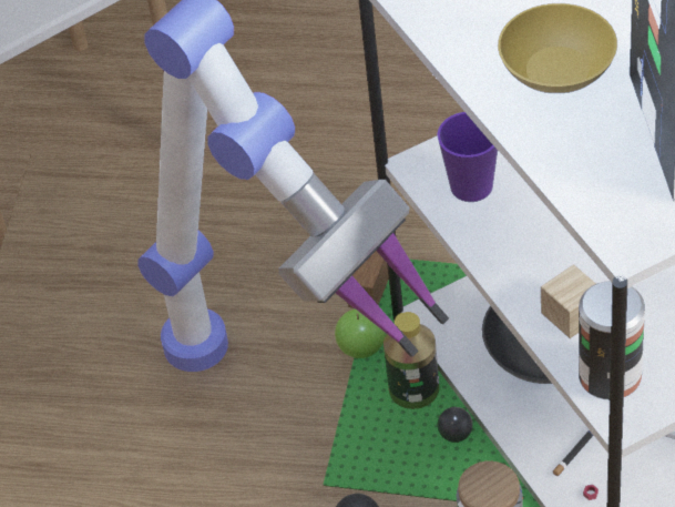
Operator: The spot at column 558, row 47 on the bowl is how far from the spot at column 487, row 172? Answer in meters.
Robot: 0.25
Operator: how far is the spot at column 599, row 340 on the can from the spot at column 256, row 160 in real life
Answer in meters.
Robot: 0.39
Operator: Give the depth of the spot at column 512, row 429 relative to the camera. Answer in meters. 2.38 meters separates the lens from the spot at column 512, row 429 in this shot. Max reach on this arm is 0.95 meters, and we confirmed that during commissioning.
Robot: 2.38
